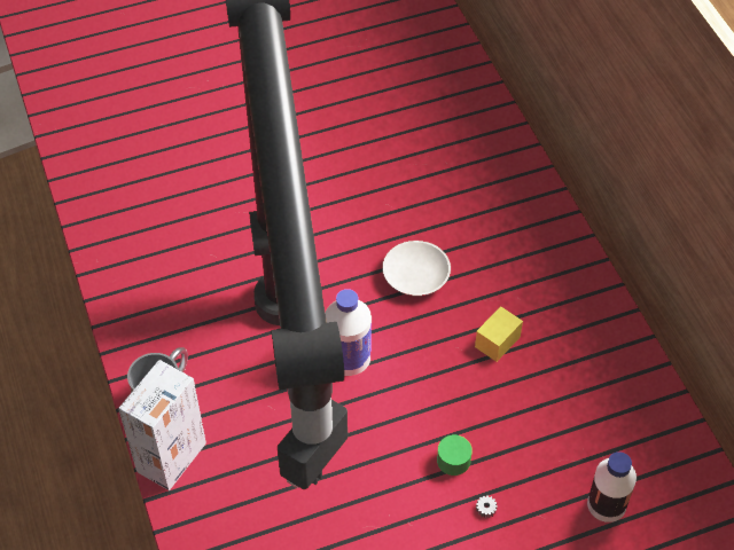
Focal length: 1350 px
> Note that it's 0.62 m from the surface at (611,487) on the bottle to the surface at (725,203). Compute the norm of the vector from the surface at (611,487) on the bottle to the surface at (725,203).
0.62 m
